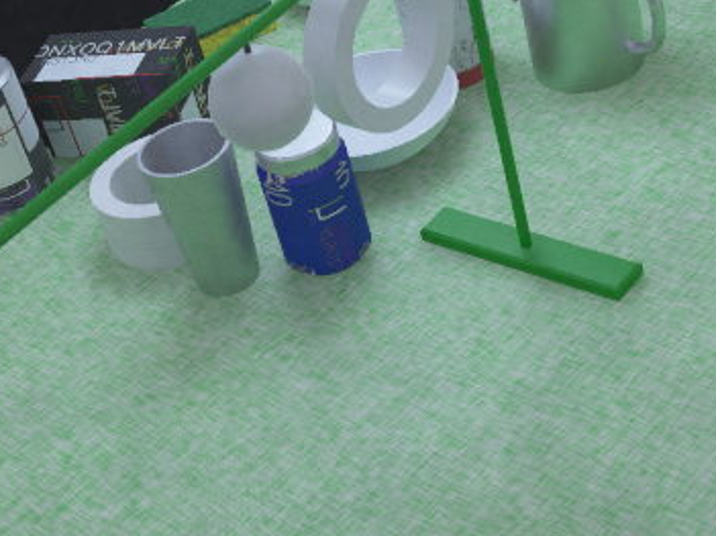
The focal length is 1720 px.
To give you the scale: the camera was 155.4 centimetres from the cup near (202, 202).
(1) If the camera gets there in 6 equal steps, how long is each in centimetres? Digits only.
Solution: 25.9
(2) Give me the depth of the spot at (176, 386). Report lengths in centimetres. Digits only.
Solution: 155
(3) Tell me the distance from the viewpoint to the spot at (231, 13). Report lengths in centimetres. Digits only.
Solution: 197.8
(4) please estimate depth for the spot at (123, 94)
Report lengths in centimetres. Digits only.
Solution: 181.2
